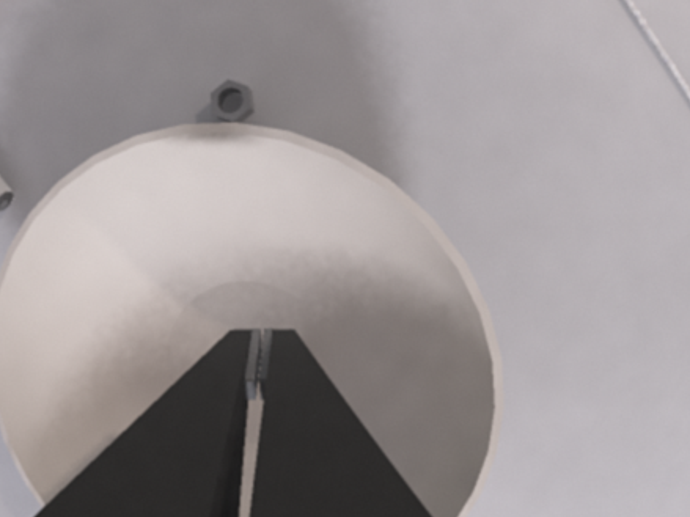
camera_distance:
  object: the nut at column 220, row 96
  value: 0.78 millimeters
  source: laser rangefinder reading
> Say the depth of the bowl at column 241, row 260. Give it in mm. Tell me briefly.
About 192 millimeters from the camera.
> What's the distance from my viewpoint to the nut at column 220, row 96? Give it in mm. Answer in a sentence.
That 0.78 millimeters doesn't fit this picture. I'd estimate 186 millimeters.
